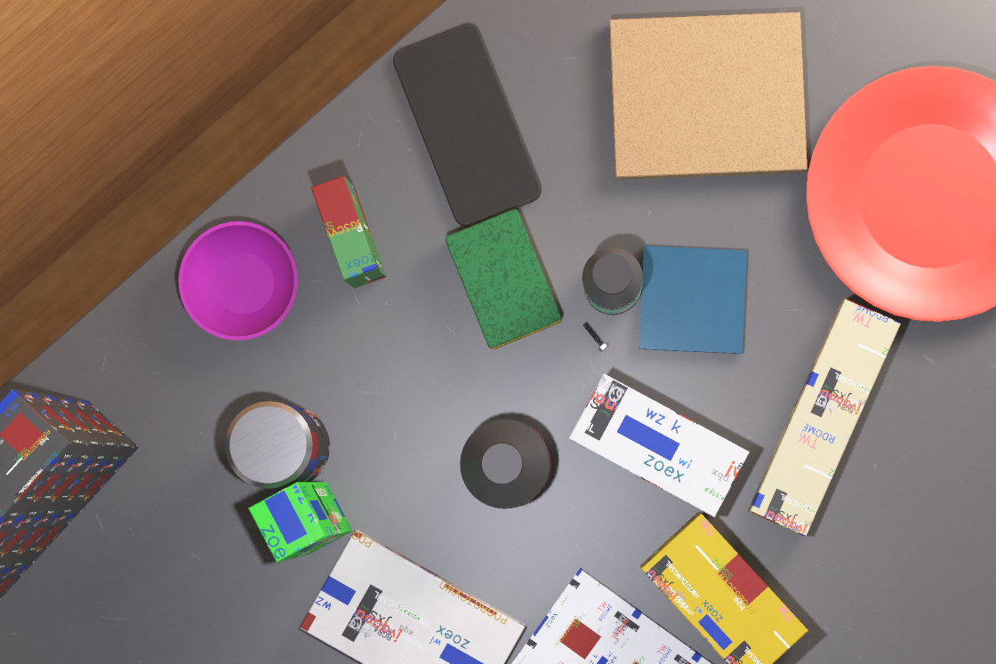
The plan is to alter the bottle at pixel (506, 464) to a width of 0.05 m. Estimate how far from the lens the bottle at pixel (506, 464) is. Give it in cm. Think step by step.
Actual size ≈ 7.0 cm
Edge pixels: (460, 464), (552, 464)
Size in pixels = 552 − 460 = 92 px
Focal length ≈ 2430 px
Depth = focal length × actual size ÷ size in pixels = 2430 × 7.0 ÷ 92 = 184.9 cm
